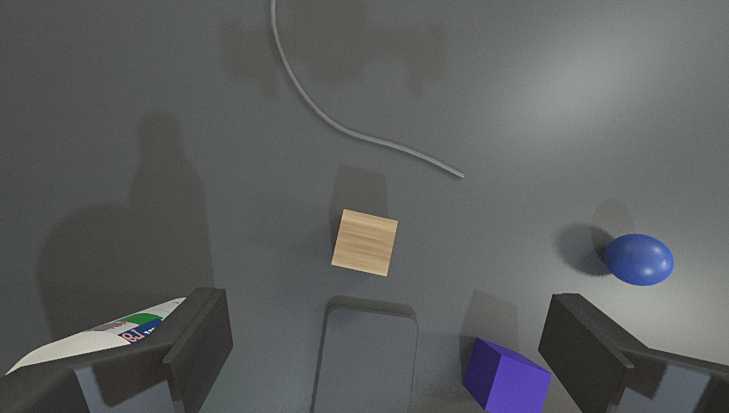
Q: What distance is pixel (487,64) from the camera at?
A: 264 millimetres
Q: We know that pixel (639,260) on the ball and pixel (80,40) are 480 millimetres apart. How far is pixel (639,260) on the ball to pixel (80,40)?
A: 480 millimetres
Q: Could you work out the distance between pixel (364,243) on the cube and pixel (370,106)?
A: 125 millimetres
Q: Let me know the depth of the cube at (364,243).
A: 210 millimetres
